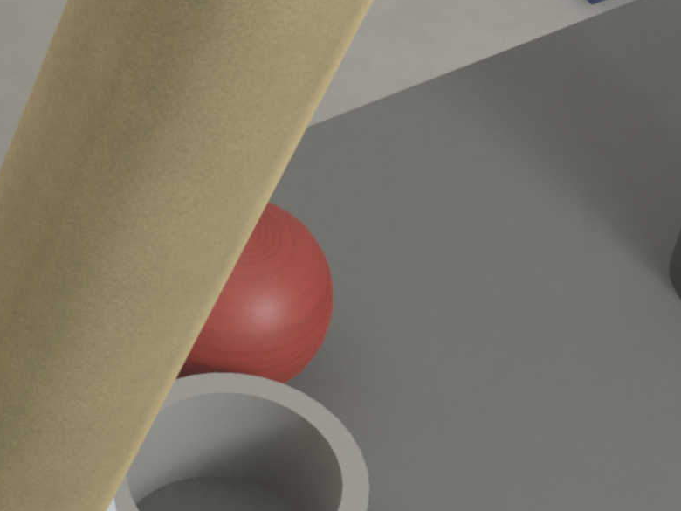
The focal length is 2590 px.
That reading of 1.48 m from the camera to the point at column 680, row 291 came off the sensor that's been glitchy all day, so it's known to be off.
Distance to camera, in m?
1.062
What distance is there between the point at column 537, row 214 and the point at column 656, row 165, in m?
0.066
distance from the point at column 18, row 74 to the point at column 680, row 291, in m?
1.335
